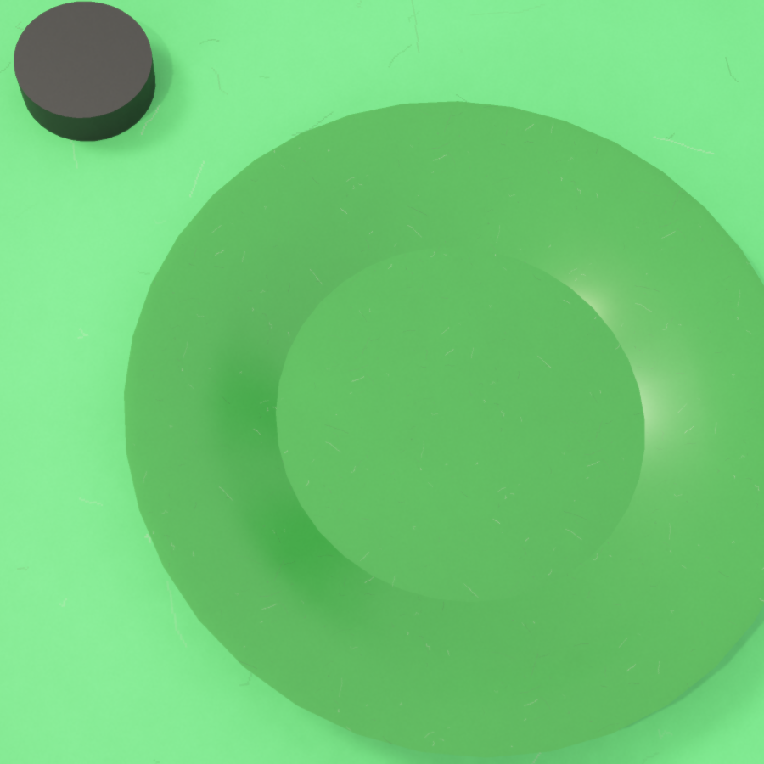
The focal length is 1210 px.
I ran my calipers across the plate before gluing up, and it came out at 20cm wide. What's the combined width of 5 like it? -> 100cm.
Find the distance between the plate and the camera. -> Approx. 37cm.
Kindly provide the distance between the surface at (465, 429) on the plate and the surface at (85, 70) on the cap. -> Approx. 16.8cm.
